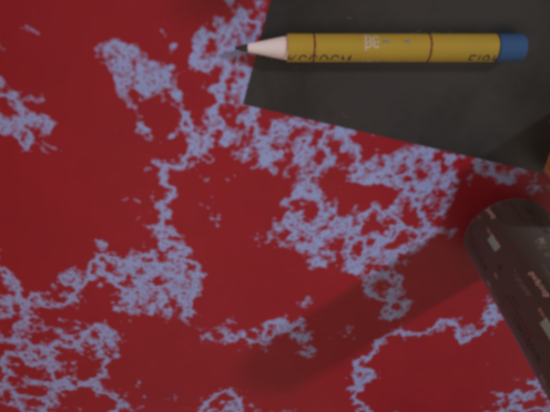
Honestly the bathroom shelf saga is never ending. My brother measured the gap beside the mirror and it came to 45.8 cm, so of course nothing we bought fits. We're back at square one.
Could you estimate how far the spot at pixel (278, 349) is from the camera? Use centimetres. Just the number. 40.8
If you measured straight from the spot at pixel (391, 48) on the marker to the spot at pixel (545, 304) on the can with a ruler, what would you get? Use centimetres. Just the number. 14.6
